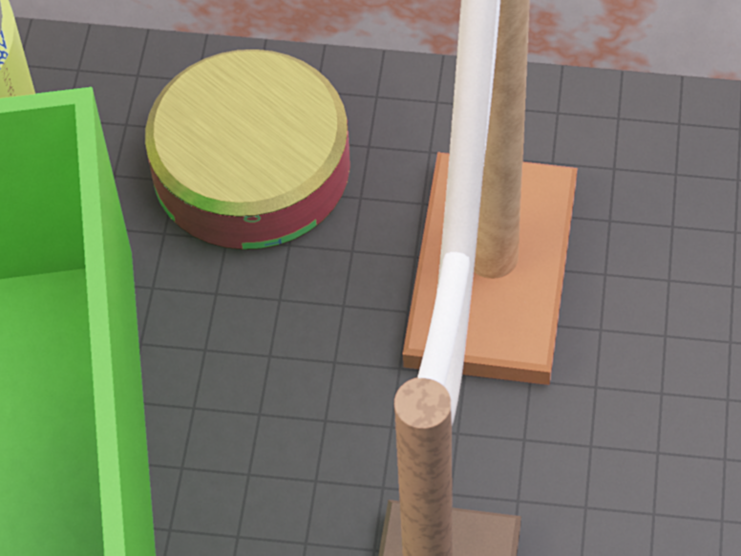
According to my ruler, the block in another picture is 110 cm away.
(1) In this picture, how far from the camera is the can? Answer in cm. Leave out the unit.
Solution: 92
